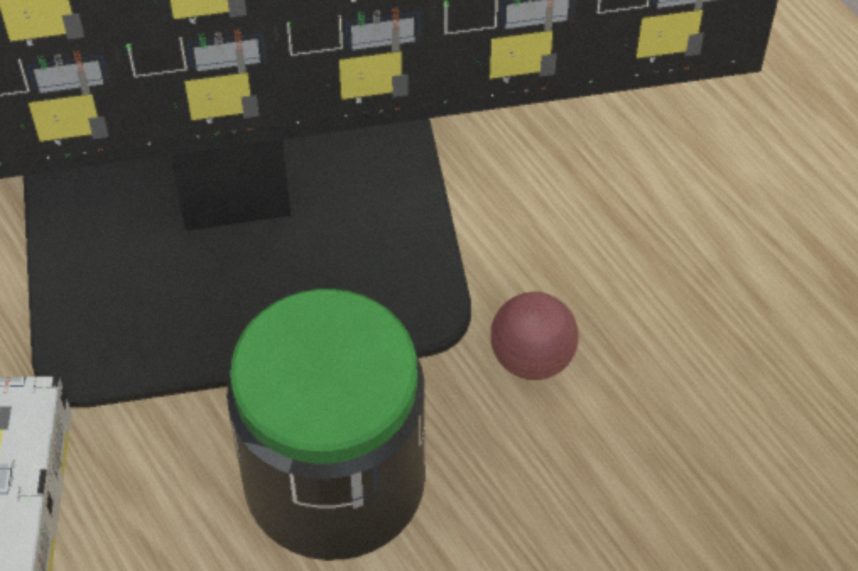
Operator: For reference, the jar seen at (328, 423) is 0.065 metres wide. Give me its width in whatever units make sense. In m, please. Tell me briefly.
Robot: The answer is 0.065 metres.
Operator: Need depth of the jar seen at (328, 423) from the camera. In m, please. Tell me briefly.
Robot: That's 0.565 metres.
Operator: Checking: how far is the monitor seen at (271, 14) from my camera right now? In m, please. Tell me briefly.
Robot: That's 0.599 metres.
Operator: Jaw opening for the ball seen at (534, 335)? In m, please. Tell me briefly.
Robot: 0.033 metres
